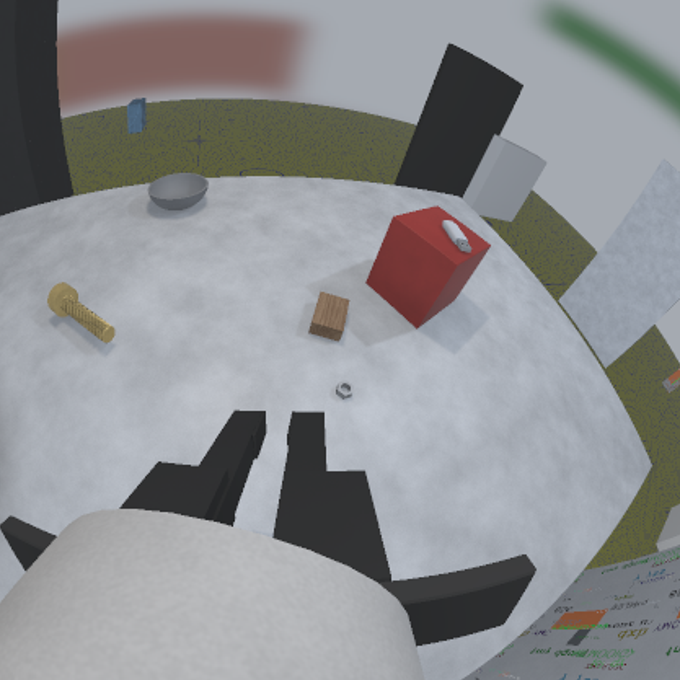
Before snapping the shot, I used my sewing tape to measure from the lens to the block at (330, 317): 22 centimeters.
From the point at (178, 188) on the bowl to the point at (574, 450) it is 46.7 centimeters.
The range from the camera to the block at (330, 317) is 22 centimeters.
